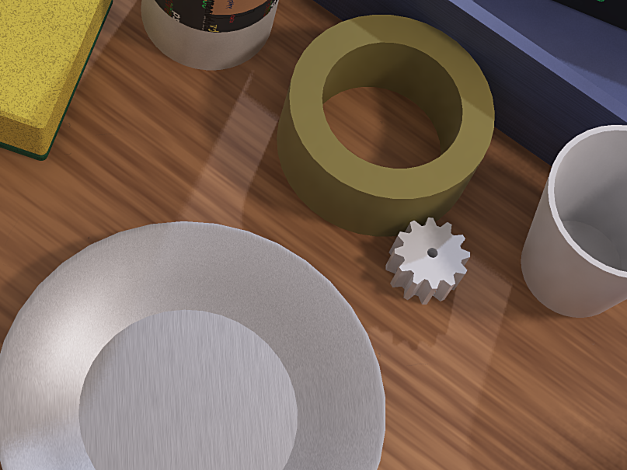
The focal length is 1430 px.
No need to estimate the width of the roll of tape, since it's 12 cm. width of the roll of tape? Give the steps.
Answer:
True size ≈ 12.0 cm (given)
No estimate is needed, so the answer is 12.0 cm.
